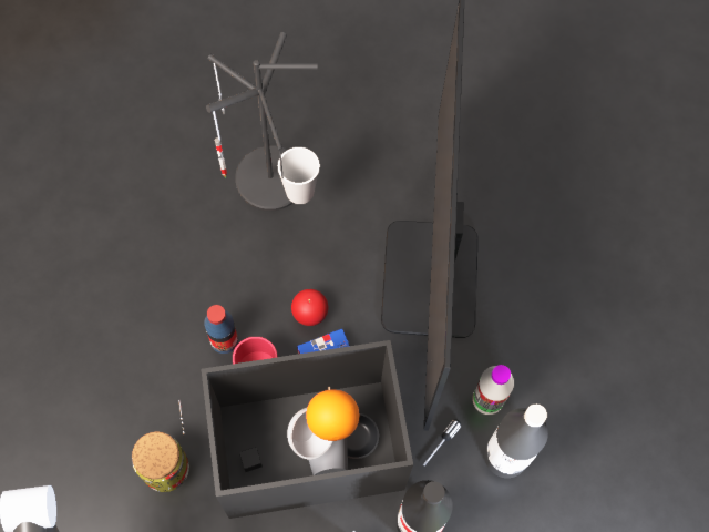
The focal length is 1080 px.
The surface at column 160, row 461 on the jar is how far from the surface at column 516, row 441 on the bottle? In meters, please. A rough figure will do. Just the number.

0.6

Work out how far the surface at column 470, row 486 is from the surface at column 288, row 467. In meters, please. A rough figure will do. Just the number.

0.3

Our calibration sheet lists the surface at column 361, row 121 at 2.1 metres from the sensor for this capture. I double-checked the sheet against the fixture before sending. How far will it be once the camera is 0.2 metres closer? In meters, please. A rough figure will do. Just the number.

1.9

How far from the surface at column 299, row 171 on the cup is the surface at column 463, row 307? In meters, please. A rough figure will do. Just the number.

0.4

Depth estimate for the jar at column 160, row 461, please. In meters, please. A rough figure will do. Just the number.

1.7

